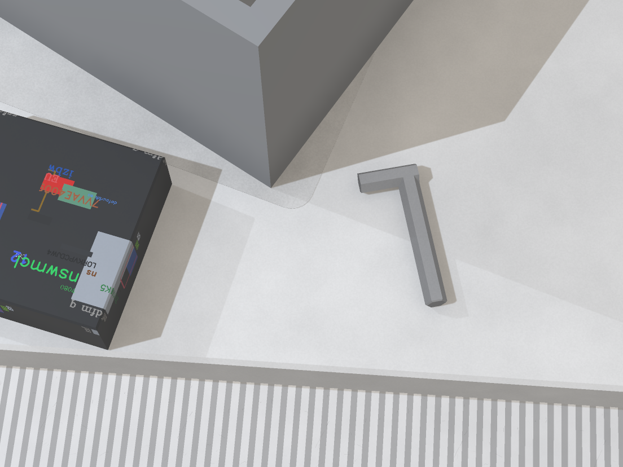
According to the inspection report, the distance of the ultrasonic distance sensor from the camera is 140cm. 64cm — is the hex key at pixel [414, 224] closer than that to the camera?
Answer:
yes
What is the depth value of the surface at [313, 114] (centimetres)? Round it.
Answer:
53cm
